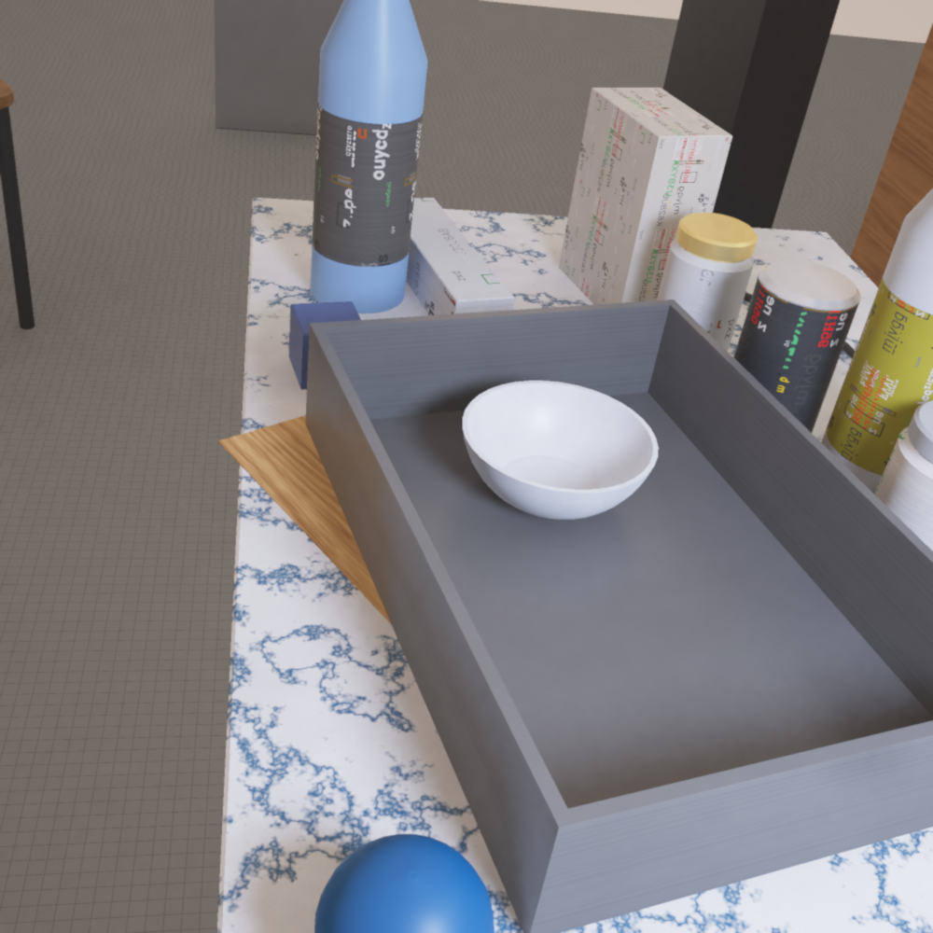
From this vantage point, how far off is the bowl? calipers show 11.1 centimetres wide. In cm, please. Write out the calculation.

Real size = 11.1 cm (your figure)
Endpoints: (467, 450), (657, 450)
Apparent size = 657 - 467 = 190 px
Focal length: about 1110 px
Depth = focal length * real size / apparent size = 1110 * 11.1 / 190 = 64.8 cm
